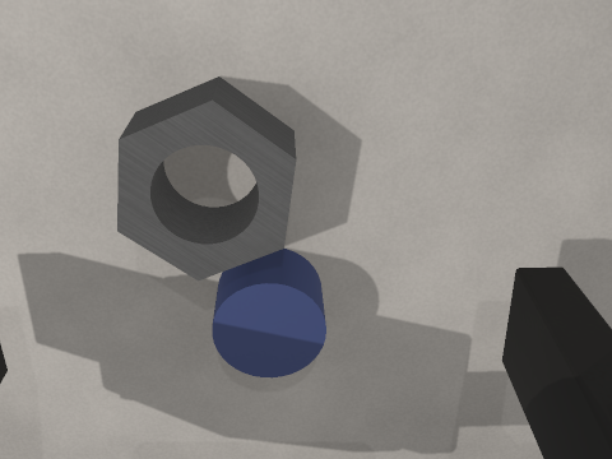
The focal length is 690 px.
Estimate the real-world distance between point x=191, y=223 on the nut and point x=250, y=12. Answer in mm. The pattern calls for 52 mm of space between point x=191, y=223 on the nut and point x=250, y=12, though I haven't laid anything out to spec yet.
~43 mm
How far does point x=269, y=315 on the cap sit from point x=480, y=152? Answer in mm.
~56 mm
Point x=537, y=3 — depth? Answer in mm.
~131 mm
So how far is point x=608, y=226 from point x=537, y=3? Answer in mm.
~53 mm
